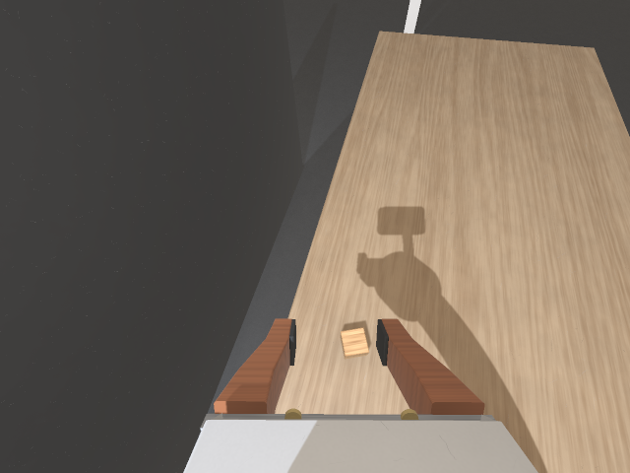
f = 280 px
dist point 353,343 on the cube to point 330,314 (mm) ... 72
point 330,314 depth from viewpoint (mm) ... 474
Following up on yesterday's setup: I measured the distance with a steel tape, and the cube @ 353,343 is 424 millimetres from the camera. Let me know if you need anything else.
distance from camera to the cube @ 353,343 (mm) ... 424
